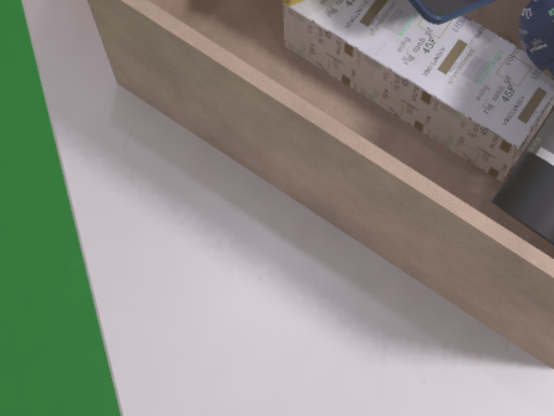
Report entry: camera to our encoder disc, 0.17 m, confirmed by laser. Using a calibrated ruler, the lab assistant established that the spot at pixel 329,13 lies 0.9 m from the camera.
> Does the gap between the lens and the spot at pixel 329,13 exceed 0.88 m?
Yes
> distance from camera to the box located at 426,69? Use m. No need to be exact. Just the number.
0.88
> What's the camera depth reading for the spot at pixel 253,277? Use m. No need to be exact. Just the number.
0.91
